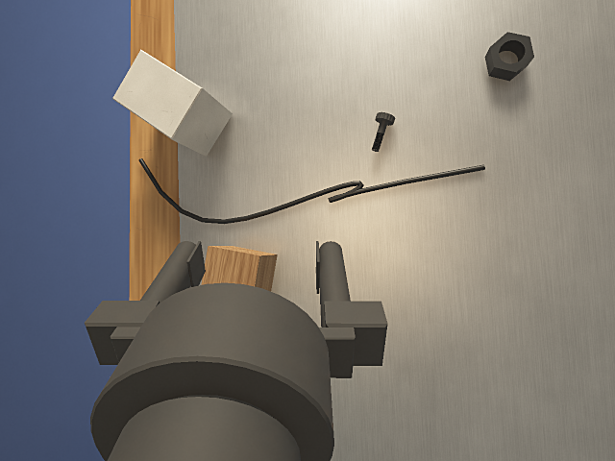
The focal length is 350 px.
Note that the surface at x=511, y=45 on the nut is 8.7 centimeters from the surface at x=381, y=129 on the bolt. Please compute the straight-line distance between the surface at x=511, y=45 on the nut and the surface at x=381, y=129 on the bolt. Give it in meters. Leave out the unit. 0.087
